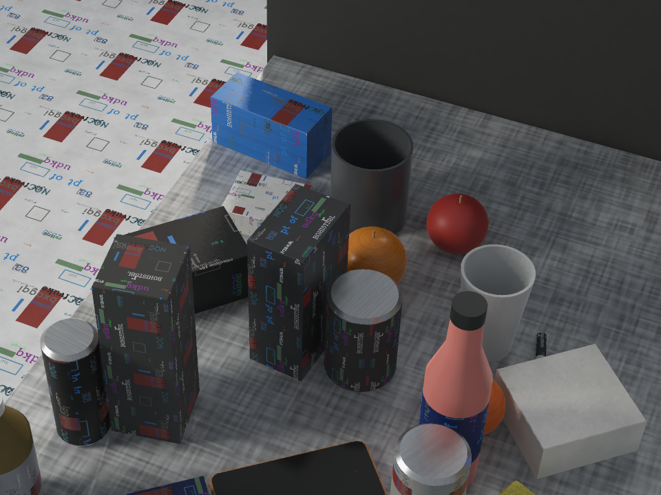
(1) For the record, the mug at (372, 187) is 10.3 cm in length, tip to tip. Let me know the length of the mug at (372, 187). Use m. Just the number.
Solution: 0.103
